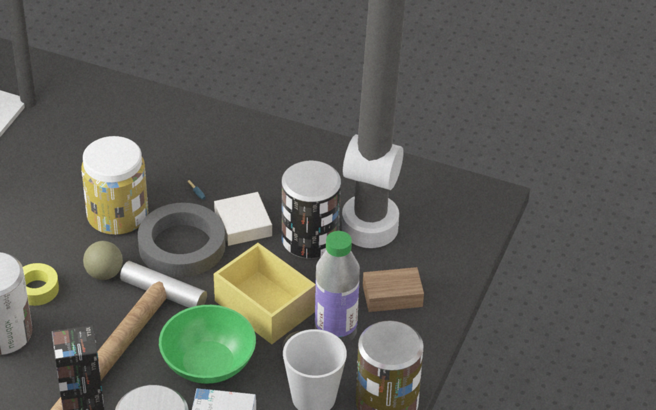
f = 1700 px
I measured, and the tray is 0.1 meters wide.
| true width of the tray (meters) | 0.1 |
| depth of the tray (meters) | 1.8 |
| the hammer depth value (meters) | 1.8 |
